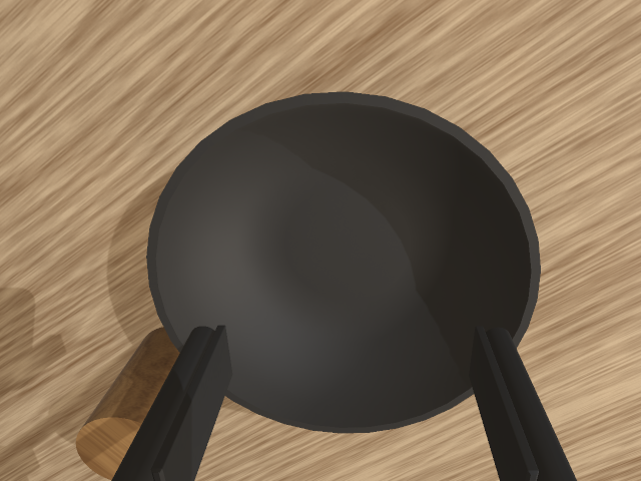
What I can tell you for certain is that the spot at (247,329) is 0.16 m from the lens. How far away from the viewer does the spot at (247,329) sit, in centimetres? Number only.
16

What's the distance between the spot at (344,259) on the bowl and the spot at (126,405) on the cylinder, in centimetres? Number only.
7.9

